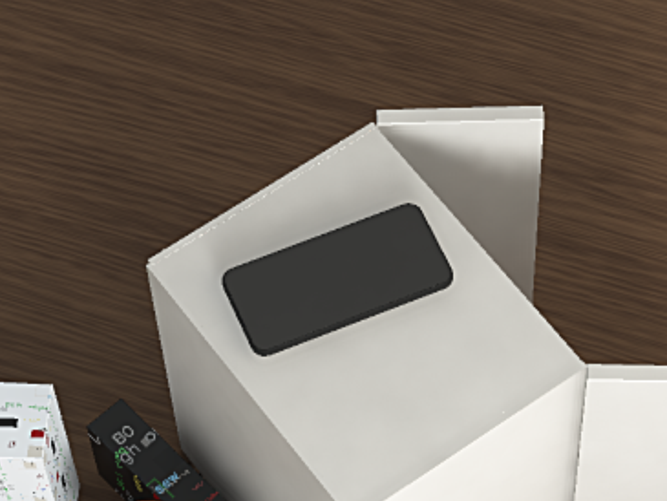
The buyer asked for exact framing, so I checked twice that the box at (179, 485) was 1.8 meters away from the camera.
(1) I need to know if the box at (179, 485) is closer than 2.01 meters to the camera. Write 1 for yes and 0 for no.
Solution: 1
